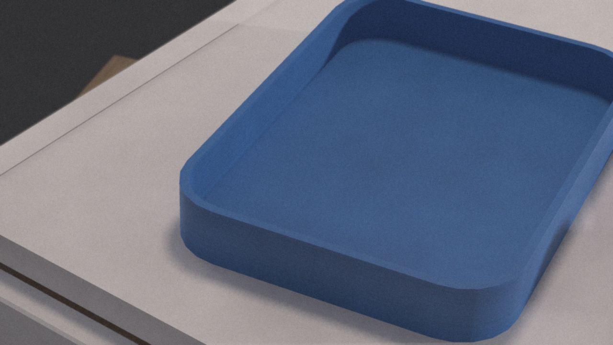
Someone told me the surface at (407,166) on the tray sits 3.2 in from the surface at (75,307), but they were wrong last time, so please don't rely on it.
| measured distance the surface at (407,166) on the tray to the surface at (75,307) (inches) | 5.4 |
